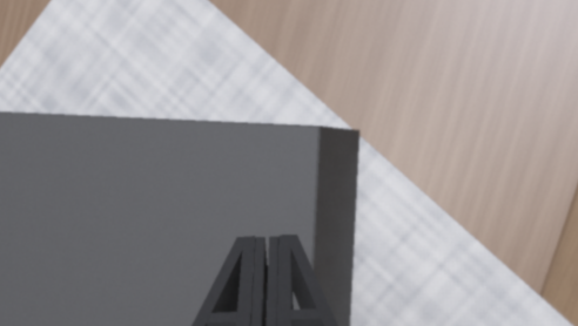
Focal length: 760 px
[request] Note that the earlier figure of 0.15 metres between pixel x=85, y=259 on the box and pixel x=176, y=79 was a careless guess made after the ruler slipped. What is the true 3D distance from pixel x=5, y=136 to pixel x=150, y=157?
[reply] The distance is about 0.07 metres.
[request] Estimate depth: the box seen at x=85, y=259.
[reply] Roughly 0.33 metres from the viewpoint.
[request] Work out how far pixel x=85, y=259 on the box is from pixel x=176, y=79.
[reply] The distance is about 0.12 metres.
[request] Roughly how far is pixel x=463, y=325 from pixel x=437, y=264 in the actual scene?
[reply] That's roughly 0.03 metres.
